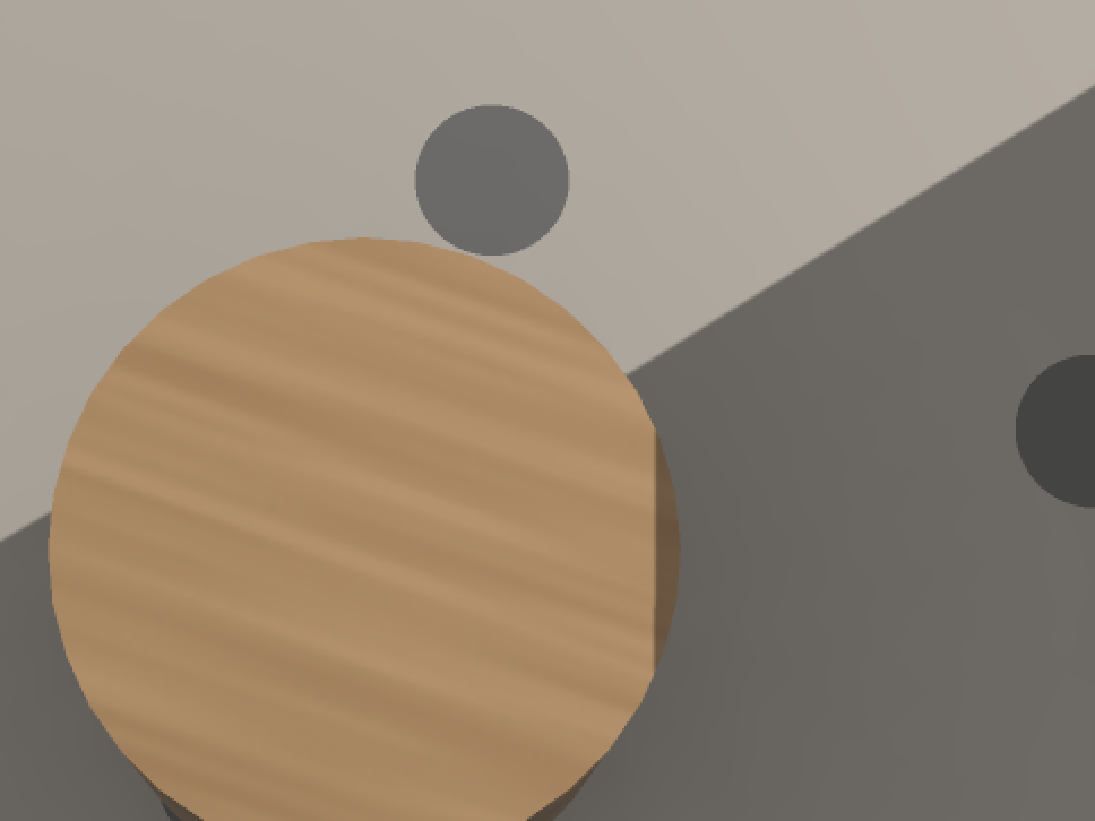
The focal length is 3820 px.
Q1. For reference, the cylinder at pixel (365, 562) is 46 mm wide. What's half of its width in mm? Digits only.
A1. 23

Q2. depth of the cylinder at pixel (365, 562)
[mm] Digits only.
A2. 277

